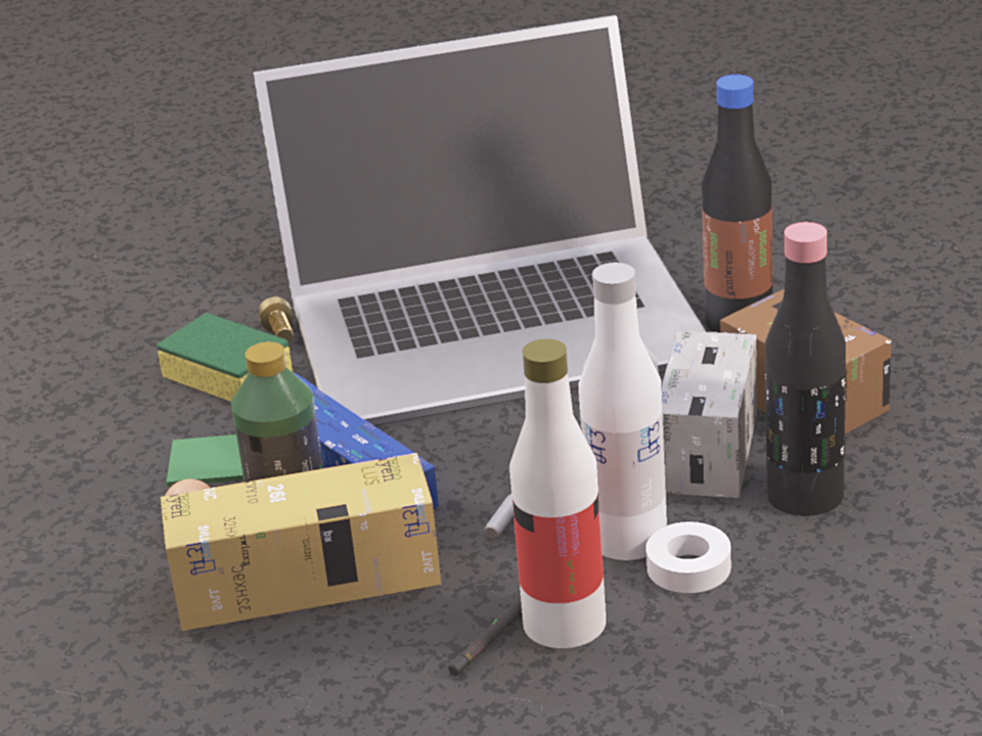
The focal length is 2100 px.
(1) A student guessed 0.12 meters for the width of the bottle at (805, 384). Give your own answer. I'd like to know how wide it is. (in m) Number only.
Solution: 0.06
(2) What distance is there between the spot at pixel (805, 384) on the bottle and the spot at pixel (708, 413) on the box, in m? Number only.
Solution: 0.09
